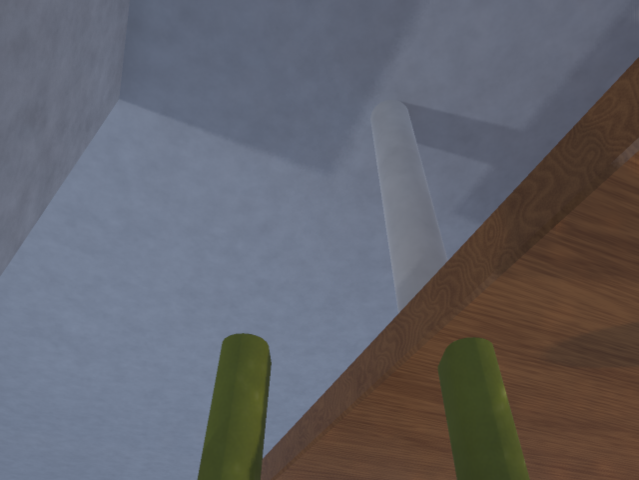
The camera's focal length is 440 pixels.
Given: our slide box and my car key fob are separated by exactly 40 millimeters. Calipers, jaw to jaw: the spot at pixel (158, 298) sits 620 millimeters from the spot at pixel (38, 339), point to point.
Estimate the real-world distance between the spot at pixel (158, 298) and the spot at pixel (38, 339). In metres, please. 0.62 m
